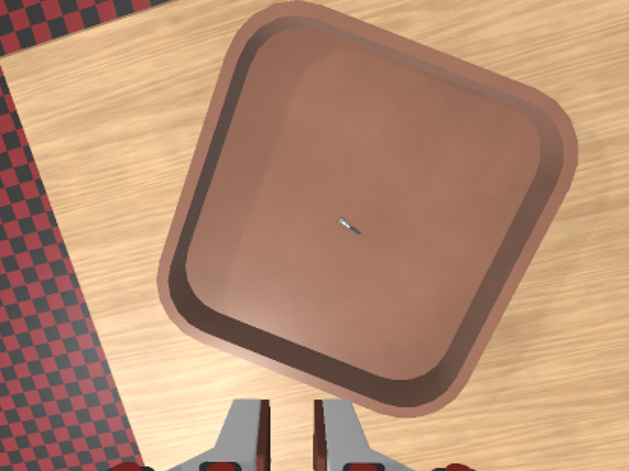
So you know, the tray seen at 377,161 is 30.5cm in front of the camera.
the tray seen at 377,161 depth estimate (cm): 30.5
